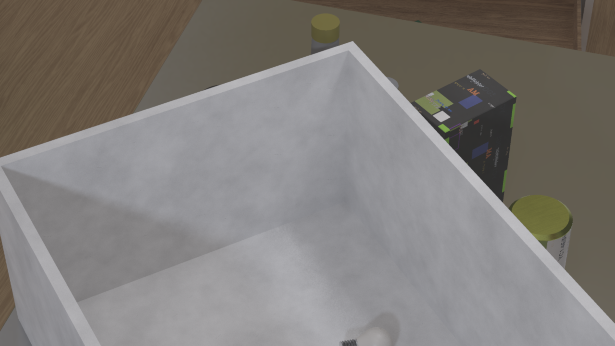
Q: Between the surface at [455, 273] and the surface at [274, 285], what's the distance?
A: roughly 0.21 meters
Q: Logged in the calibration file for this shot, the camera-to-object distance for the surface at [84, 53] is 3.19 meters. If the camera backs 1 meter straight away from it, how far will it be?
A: 4.19 meters
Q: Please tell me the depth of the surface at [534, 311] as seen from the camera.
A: roughly 1.26 meters
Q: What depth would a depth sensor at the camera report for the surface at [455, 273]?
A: roughly 1.39 meters
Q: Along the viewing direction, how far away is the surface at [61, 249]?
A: roughly 1.42 meters
